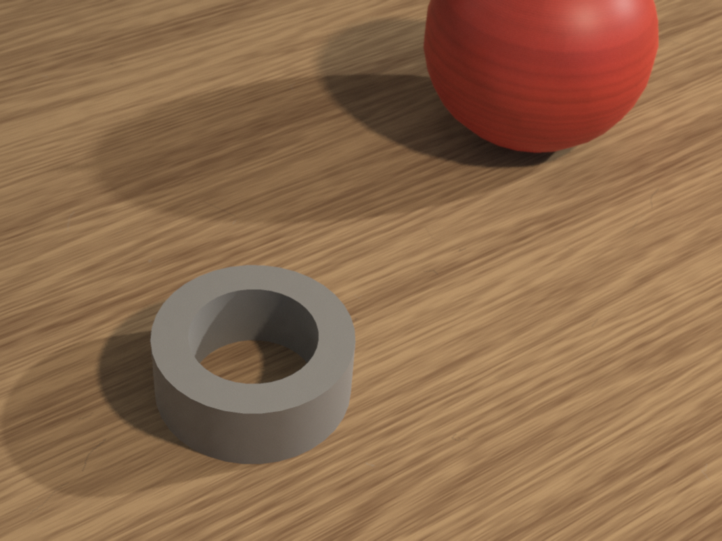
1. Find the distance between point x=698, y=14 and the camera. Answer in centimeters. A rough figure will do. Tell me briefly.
It's roughly 45cm from the lens.
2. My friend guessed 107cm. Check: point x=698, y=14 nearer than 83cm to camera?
yes
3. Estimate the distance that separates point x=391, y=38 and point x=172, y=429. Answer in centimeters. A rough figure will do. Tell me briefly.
The distance is about 19cm.
